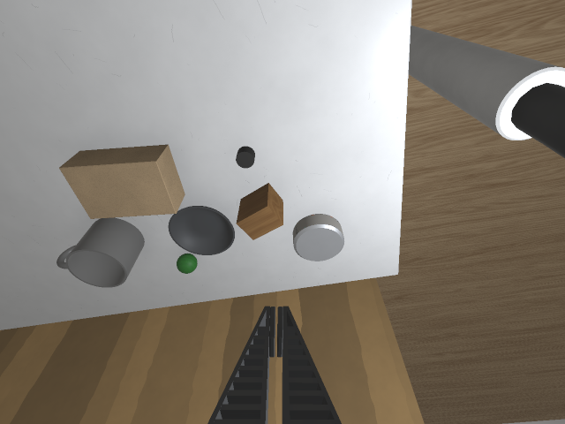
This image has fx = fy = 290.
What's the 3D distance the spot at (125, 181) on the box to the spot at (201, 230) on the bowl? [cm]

15.3 centimeters

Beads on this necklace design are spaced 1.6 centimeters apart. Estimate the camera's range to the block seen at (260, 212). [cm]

40.1 centimeters

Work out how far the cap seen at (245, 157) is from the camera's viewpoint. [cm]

39.7 centimeters

